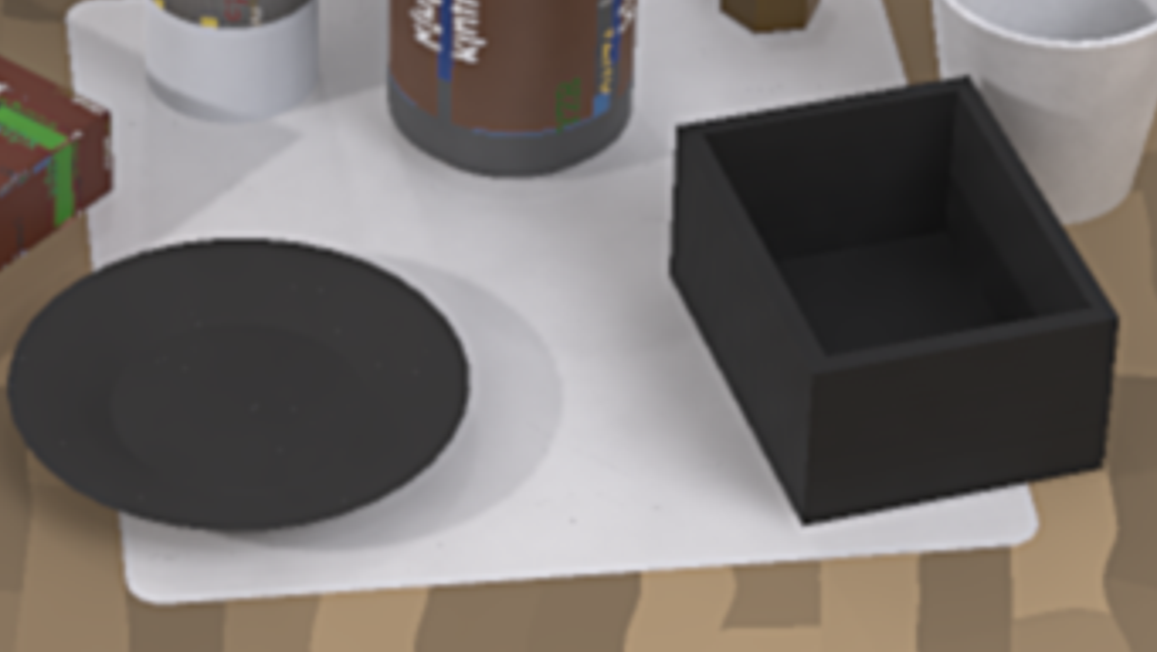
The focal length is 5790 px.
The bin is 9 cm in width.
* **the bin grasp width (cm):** 9
